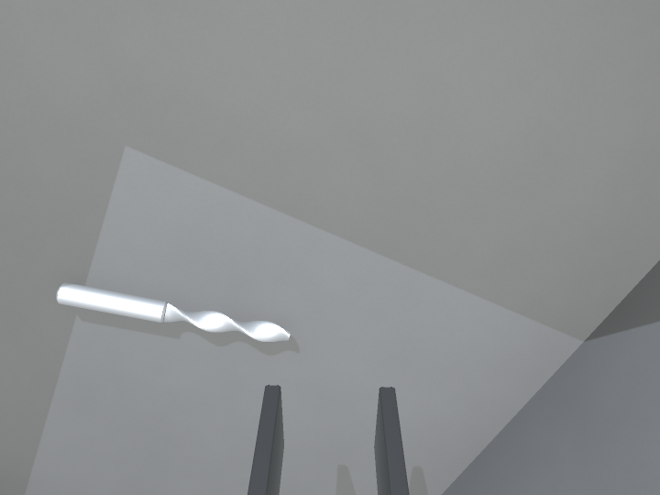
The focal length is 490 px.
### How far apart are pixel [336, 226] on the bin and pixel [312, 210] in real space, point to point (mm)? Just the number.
9

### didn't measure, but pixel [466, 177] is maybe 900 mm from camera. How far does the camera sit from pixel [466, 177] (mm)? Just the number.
139

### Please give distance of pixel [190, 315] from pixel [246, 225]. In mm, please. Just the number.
36

